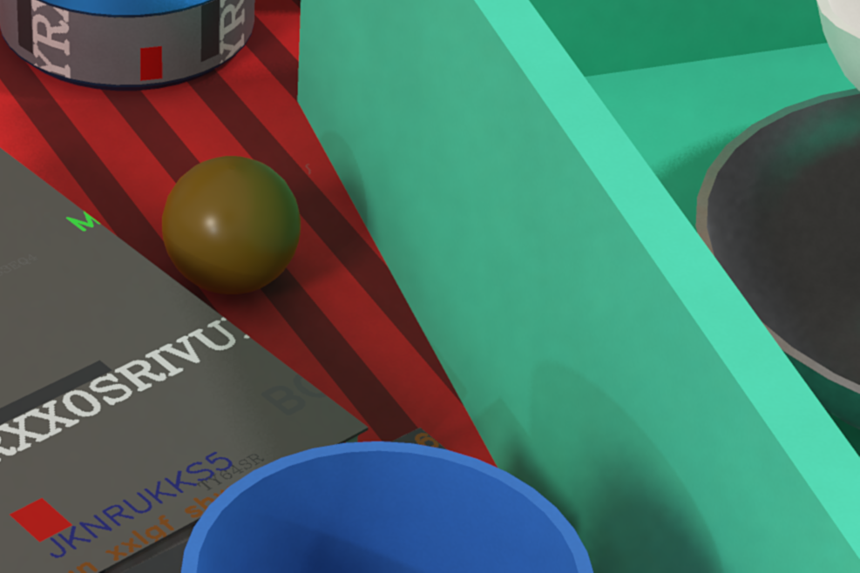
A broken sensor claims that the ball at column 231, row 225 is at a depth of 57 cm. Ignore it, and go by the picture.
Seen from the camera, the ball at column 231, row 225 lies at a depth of 71.4 cm.
